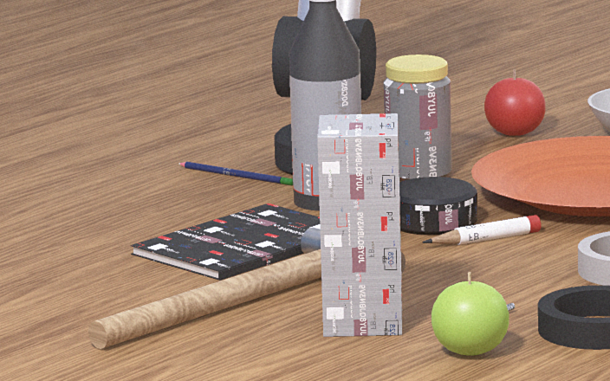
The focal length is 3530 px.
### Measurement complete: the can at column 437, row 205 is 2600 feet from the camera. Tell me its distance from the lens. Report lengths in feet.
Roughly 10.9 feet. The 2600 feet figure must have the wrong number or unit.

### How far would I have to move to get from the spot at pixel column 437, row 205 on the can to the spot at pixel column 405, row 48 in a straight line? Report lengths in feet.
~2.4 feet

